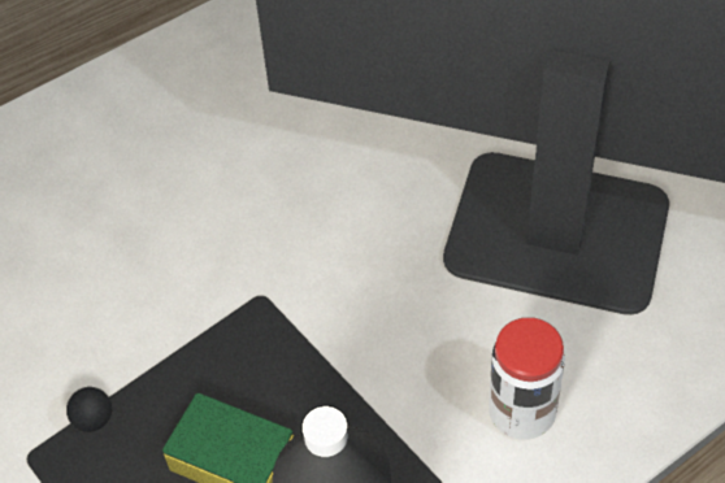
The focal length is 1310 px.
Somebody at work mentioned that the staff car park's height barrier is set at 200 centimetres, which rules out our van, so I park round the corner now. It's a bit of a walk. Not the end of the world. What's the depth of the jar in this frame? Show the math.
Real size ≈ 6.2 cm
Edge pixels: (492, 373), (560, 383)
Apparent size = √((560 - 492)² + (383 - 373)²) = 69 px
Distance from the camera = focal length · real size / apparent size = 1310 · 6.2 / 69 = 117.7 cm
